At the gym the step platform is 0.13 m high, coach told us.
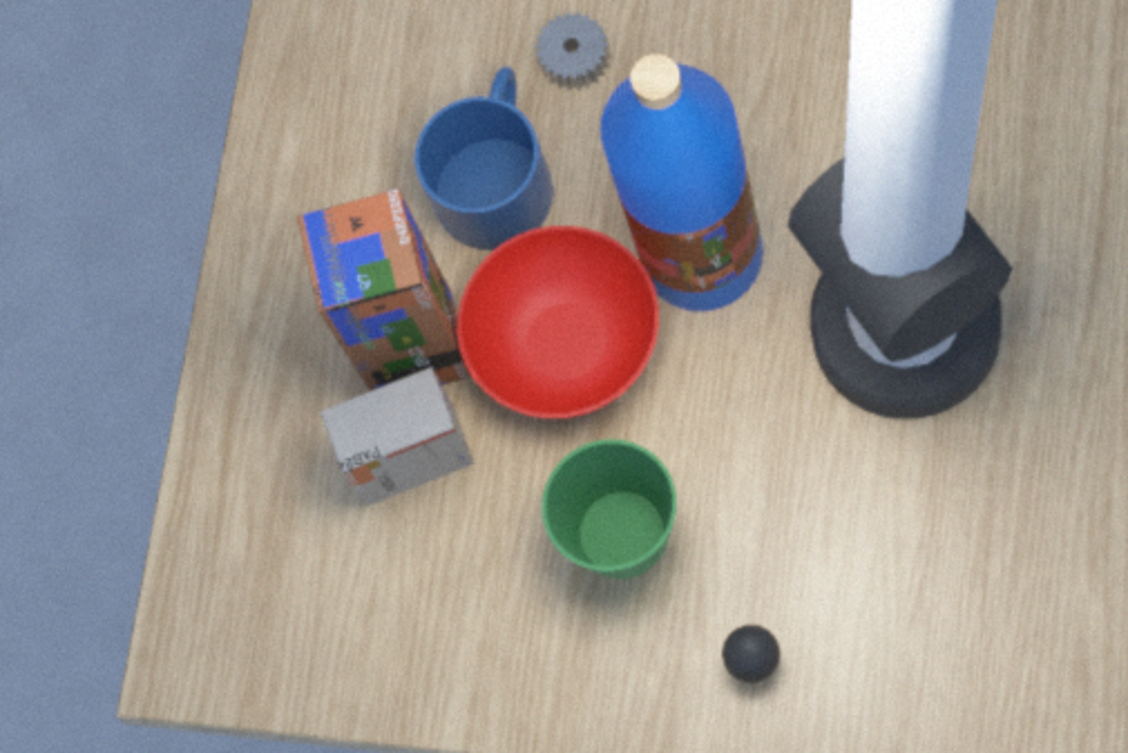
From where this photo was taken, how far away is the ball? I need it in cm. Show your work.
True span: about 3.7 cm
Endpoints: (722, 653), (778, 653)
Span in pixels = 778 - 722 = 56 px
Focal length: about 2970 px
Depth = focal length * true span / span in pixels = 2970 * 3.7 / 56 = 196.2 cm
